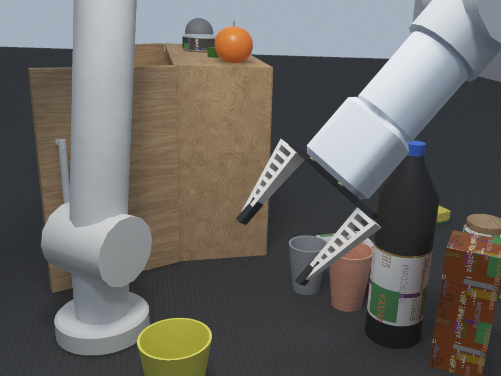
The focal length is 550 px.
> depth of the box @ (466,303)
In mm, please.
744
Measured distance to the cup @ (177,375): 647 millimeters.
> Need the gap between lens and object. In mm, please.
647
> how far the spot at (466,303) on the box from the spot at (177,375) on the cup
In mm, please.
390
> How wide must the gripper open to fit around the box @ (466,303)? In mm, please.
73
